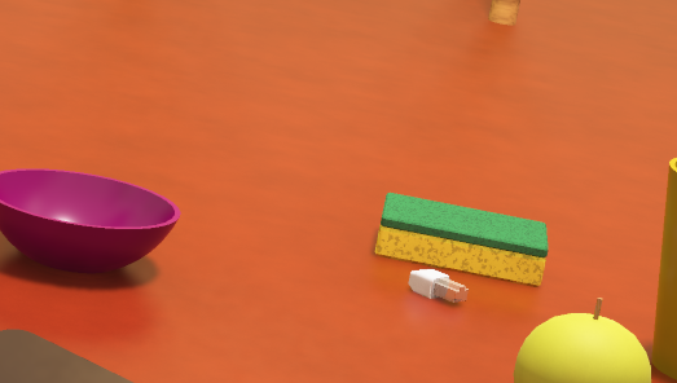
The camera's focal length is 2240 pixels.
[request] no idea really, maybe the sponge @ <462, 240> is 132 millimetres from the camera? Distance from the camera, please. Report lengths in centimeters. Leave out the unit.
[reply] 129.5
